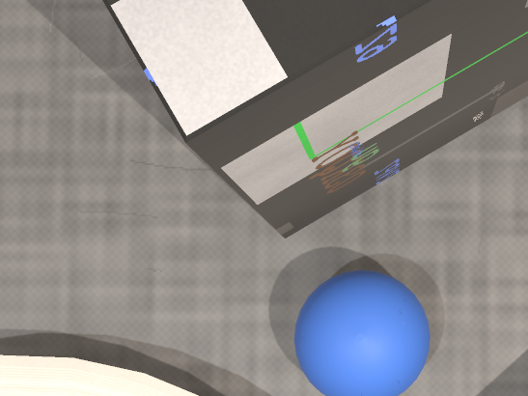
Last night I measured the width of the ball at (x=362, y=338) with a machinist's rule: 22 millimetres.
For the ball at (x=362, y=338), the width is 22 millimetres.
